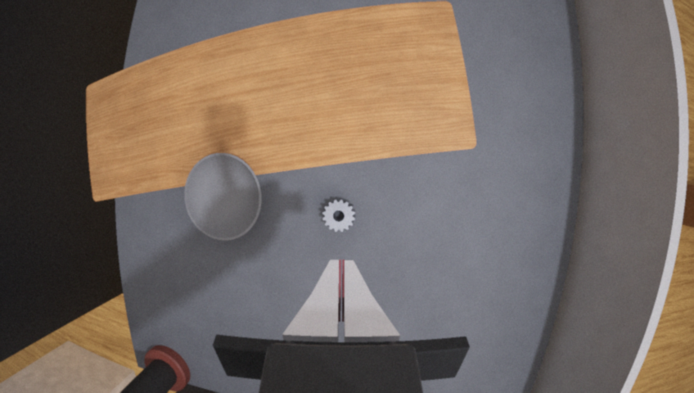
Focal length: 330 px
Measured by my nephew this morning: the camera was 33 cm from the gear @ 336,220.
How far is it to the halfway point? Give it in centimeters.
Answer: 16.5cm
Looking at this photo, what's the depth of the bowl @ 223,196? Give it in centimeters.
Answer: 34.9cm
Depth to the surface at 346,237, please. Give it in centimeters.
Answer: 34.7cm
